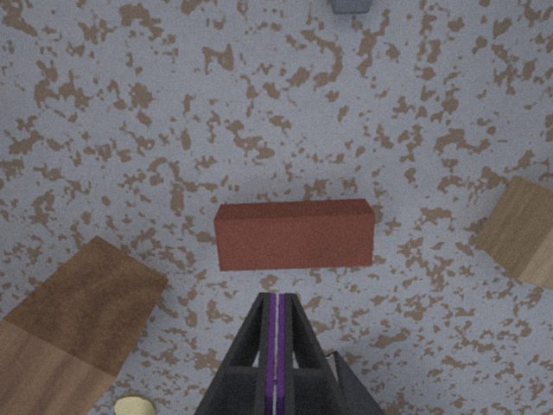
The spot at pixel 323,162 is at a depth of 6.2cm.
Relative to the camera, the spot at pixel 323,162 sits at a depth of 6.2cm.
